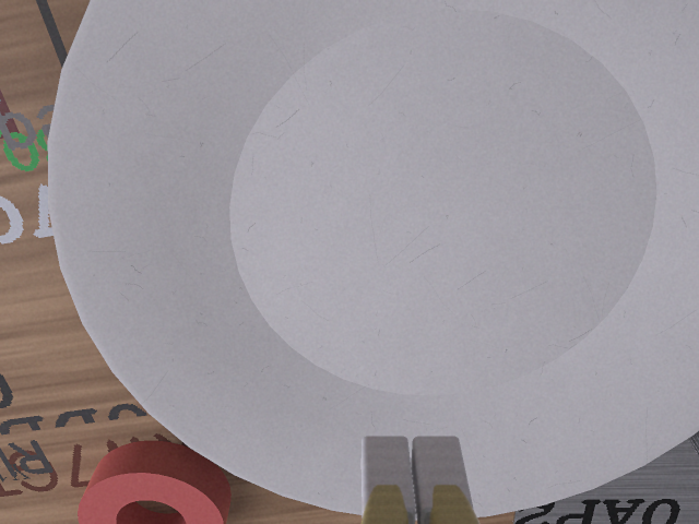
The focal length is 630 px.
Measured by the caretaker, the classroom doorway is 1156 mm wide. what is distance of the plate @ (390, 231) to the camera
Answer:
230 mm
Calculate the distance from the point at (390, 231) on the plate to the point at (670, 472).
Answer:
185 mm
